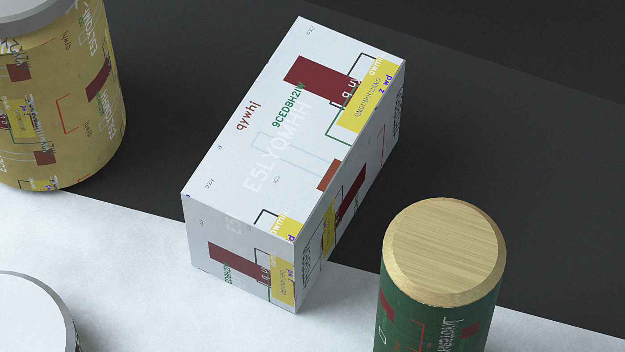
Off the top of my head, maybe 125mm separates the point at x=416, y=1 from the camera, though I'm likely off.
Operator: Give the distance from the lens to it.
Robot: Roughly 1960mm.
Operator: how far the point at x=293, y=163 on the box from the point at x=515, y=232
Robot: Roughly 142mm.
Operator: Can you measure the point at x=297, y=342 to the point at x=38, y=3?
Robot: Roughly 216mm.
